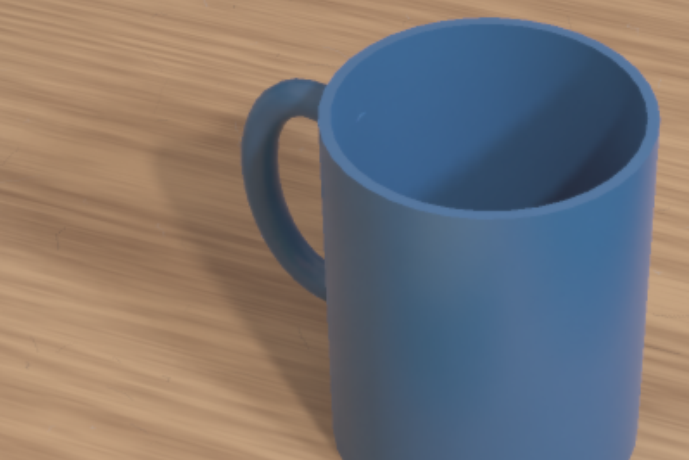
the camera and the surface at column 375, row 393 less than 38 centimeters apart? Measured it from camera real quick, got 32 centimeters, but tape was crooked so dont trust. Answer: no
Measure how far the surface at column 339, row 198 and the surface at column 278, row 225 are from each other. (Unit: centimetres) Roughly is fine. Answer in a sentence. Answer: In the real scene, the surface at column 339, row 198 and the surface at column 278, row 225 are separated by 8 centimeters, point to point.
